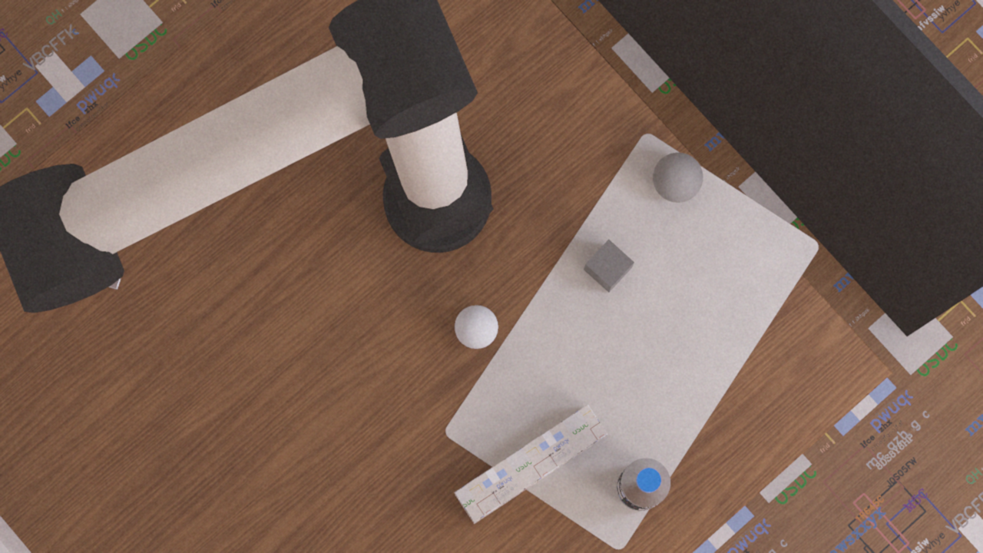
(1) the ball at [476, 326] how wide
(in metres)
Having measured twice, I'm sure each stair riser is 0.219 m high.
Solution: 0.06
